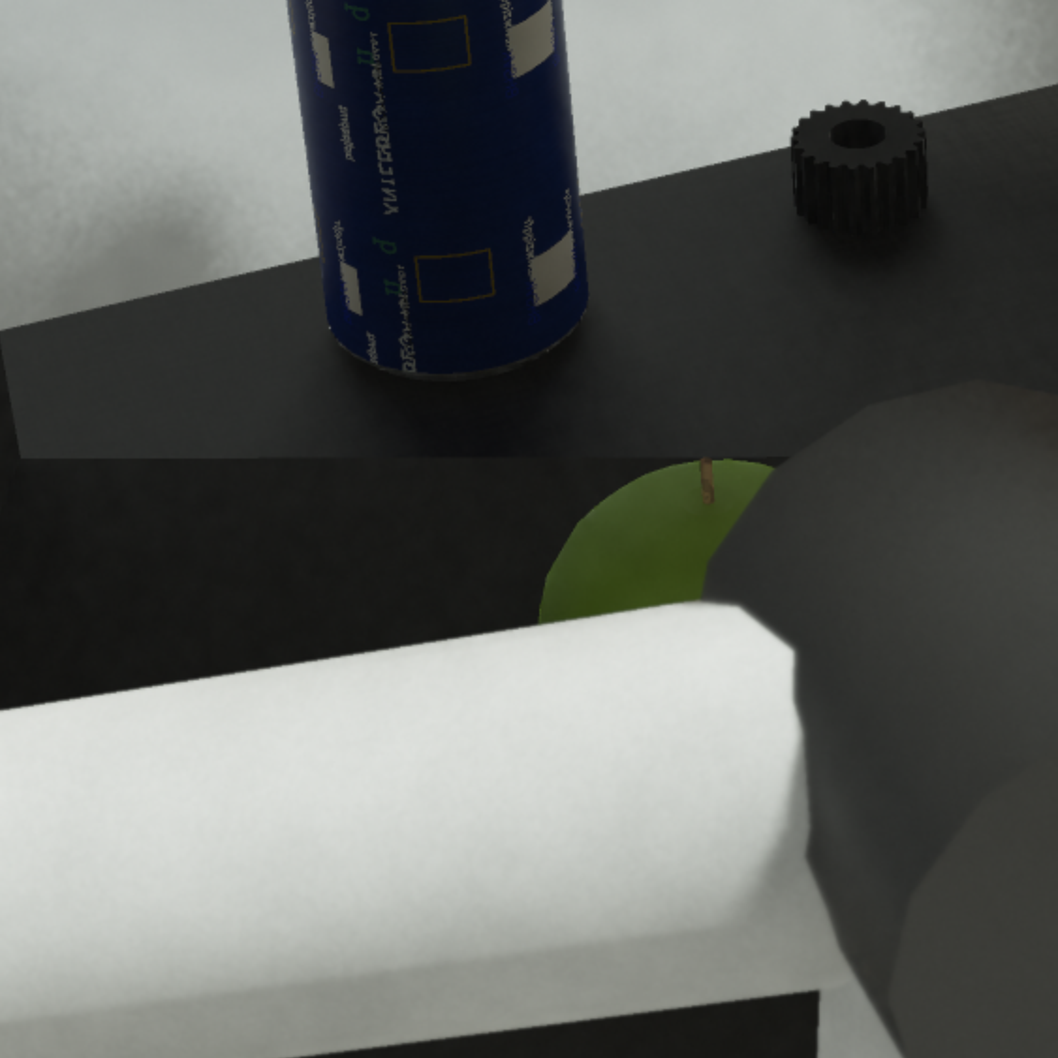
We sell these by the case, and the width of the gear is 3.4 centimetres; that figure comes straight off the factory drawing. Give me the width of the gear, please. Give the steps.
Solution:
Actual size: about 3.4 cm (your figure)
No estimate is needed, so the answer is 3.4 cm.
